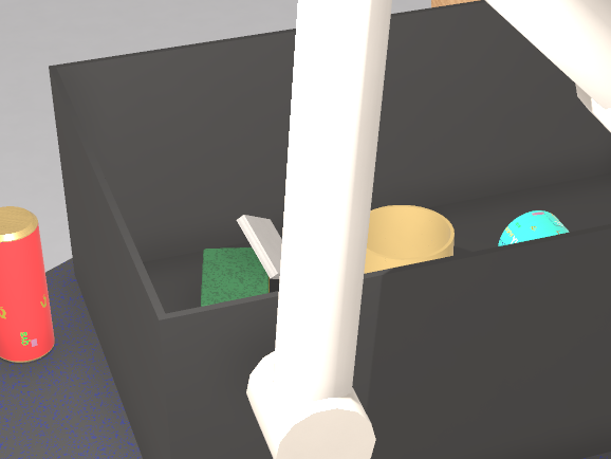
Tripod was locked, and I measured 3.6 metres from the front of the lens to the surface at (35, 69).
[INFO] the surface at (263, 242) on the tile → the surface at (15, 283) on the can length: 0.243 metres.
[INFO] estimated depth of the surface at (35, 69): 3.6 metres.
